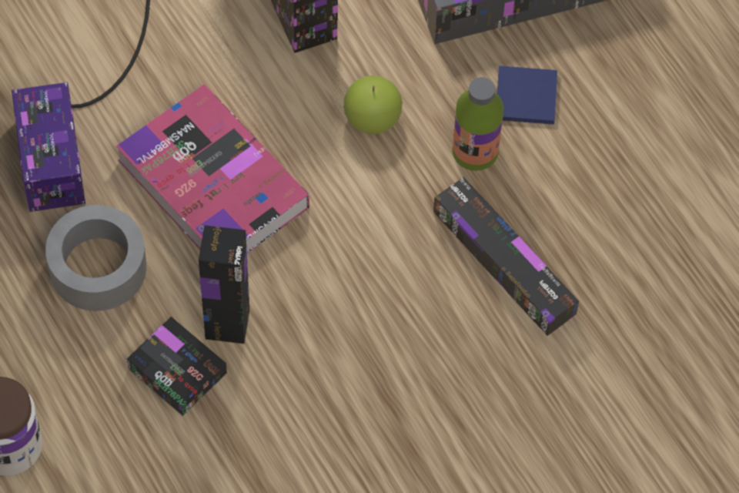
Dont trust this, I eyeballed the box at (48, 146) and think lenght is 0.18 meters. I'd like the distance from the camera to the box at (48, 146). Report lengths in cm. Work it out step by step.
True size ≈ 14.3 cm
Endpoints: (39, 86), (56, 207)
Size in the image = sqrt((56 - 39)^2 + (207 - 86)^2) = 122 px
Focal length ≈ 2650 px
Depth = focal length * true size / size in the image = 2650 * 14.3 / 122 = 310.6 cm
